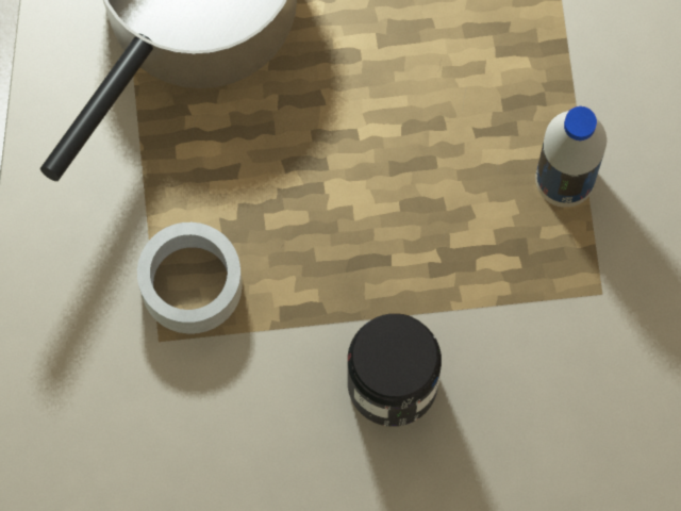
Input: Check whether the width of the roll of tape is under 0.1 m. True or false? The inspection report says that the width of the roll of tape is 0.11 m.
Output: false
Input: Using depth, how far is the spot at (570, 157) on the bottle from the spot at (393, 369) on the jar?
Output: 0.29 m
